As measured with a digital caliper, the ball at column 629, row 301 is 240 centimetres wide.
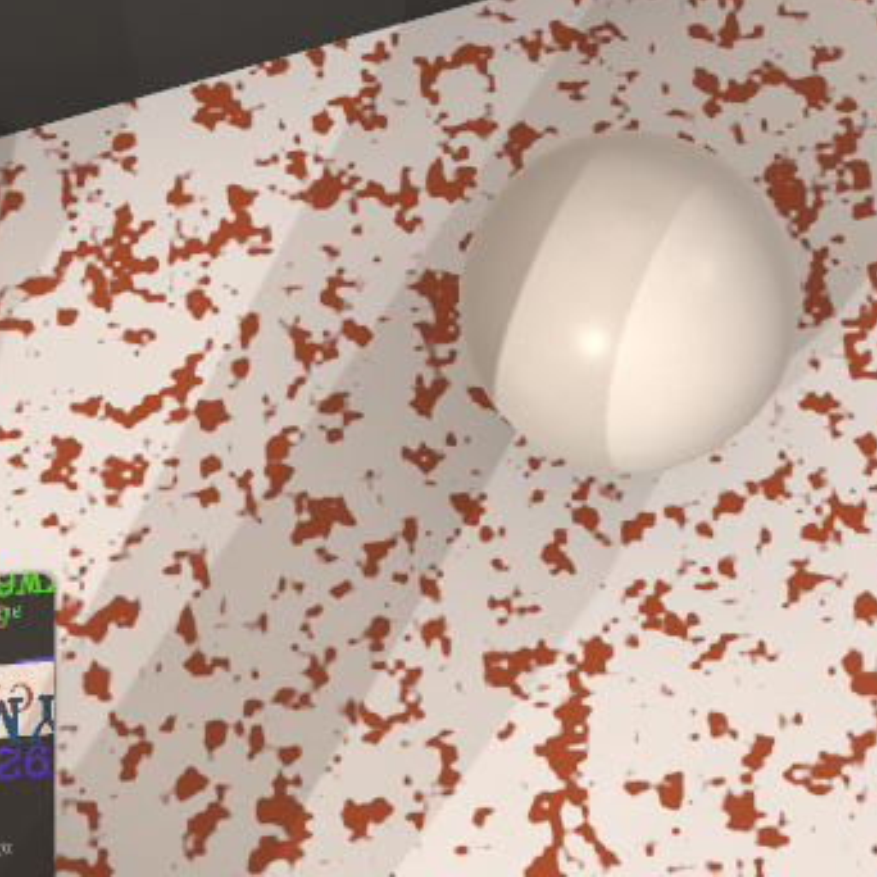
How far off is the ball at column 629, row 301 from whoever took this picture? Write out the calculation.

240 centimetres can't be right, so I'll go by the picture.
Actual span ≈ 5.5 cm
Opposite edges: (460, 300), (798, 300)
Span in the image = 798 - 460 = 338 px
Focal length ≈ 2610 px
Depth = focal length × actual span / span in the image = 2610 × 5.5 / 338 = 42.5 cm
